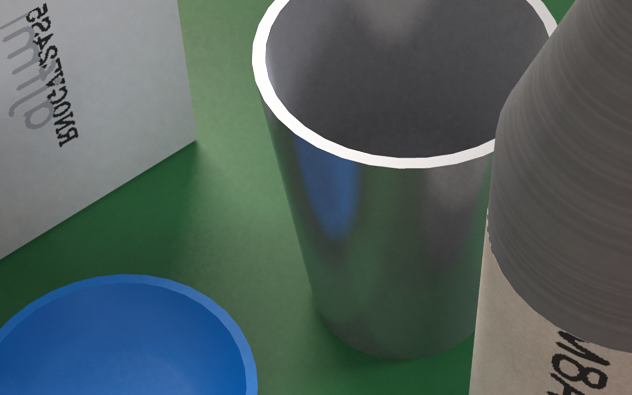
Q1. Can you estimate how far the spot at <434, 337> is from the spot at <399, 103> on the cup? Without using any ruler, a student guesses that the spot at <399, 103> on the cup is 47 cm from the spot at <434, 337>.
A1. About 7 cm.

